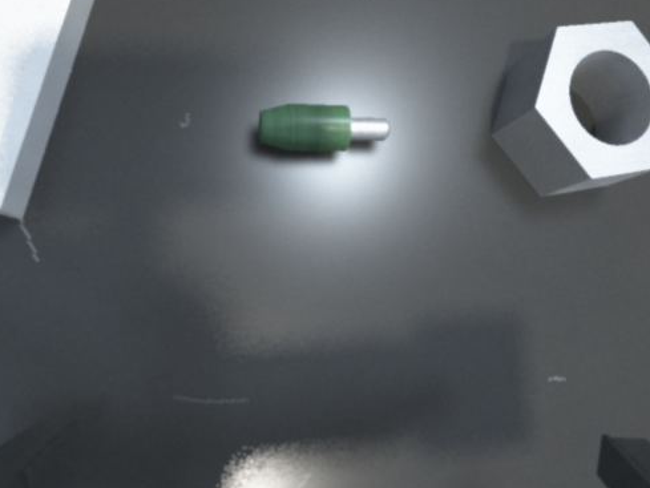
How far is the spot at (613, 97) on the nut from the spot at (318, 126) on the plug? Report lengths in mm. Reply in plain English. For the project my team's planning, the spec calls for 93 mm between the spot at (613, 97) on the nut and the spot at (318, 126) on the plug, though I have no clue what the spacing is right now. approx 85 mm
